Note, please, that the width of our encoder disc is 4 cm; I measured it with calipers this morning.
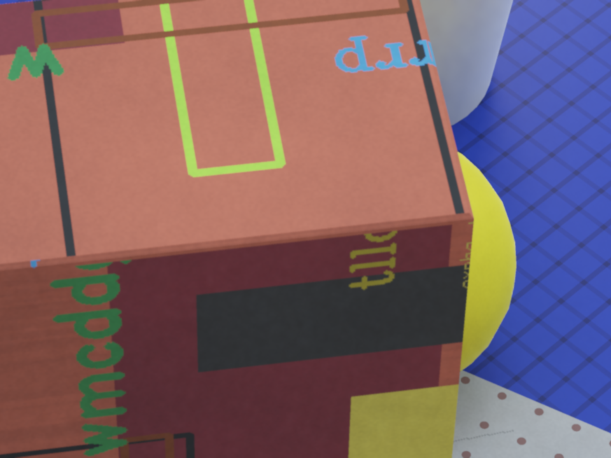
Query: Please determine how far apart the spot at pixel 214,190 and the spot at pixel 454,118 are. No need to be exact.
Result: About 29 cm.
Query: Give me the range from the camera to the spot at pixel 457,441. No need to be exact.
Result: About 72 cm.
